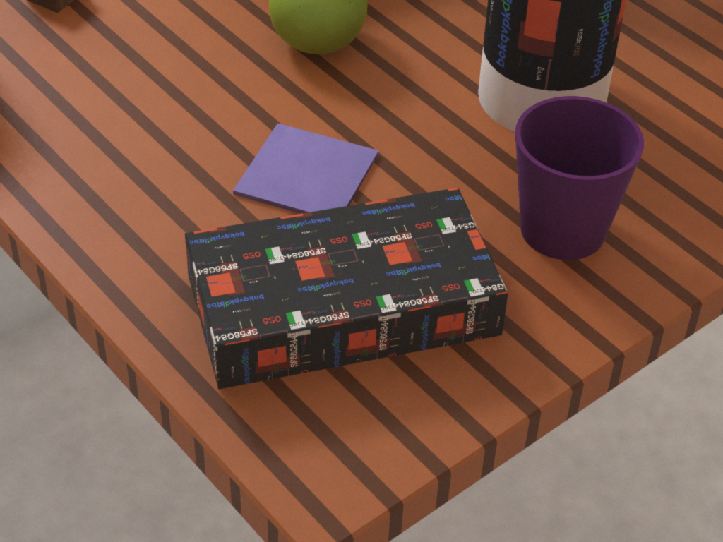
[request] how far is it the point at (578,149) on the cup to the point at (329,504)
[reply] 28.4 centimeters
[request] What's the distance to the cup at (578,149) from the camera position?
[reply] 88.5 centimeters
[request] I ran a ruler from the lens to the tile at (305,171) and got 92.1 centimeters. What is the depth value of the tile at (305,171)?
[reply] 92.1 centimeters
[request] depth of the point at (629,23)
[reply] 105 centimeters
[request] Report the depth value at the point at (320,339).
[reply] 79 centimeters
